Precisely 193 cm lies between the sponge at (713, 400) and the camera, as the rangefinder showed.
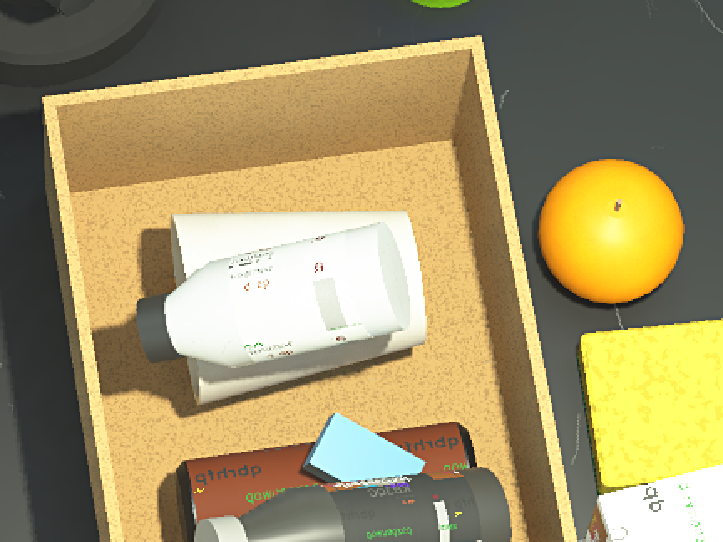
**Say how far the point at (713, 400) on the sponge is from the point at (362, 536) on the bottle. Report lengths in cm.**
I get 18 cm.

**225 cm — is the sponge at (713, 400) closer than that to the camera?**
yes

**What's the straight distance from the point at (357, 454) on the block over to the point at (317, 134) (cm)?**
Straight line: 15 cm.

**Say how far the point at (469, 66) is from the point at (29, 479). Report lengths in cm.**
It comes to 24 cm.

